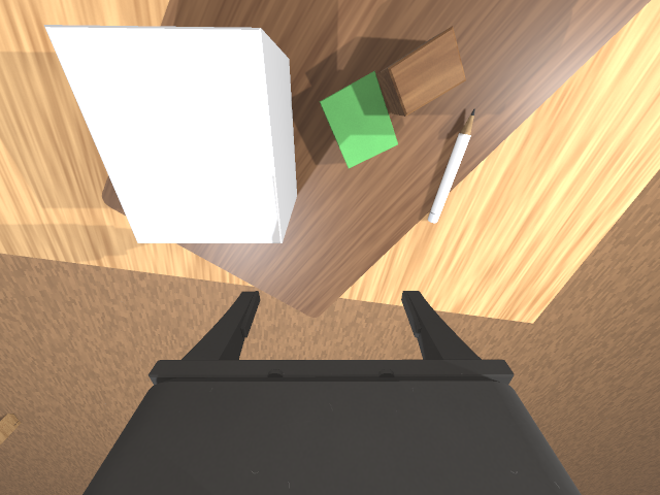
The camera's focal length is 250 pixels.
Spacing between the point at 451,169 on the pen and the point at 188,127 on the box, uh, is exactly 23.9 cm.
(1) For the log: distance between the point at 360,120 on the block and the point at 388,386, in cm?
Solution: It comes to 21 cm.
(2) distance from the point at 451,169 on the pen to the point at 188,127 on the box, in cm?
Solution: The stated value is 23.9 cm.
